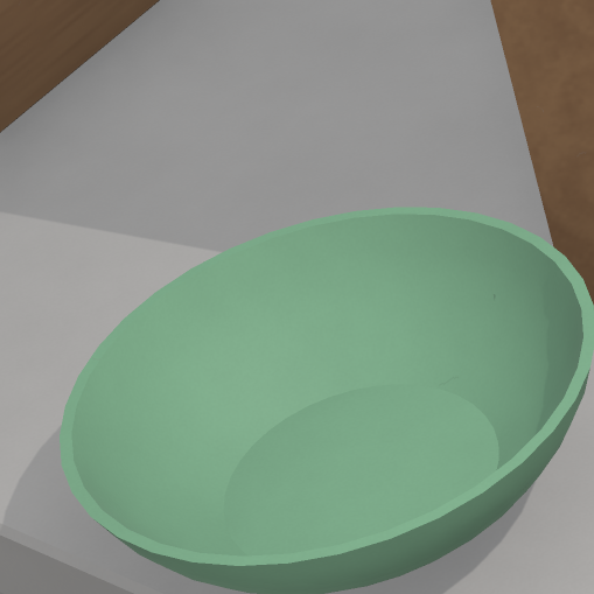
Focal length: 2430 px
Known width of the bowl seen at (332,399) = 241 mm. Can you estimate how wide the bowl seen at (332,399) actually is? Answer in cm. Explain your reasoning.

Physical size ≈ 24.1 cm, as given
There's nothing to calculate: the width is 24.1 cm.
